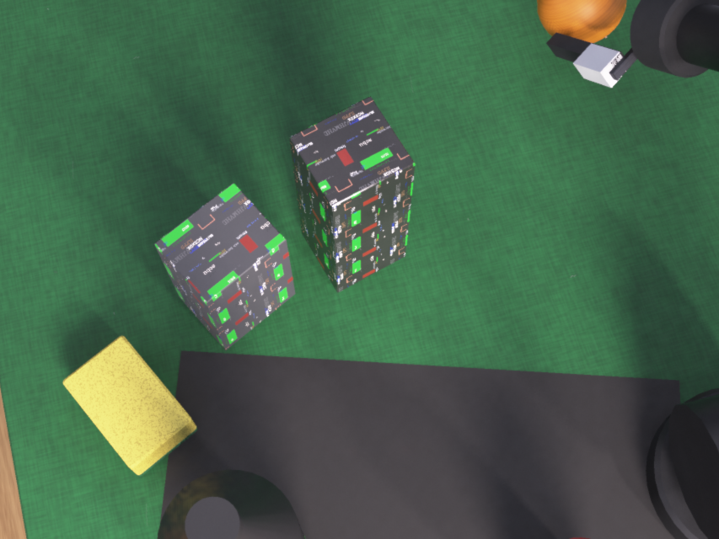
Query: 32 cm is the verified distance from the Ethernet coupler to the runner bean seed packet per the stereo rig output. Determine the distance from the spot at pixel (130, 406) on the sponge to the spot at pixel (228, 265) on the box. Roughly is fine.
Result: 15 cm
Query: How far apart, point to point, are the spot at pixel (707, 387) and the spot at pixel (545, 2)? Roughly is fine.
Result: 36 cm
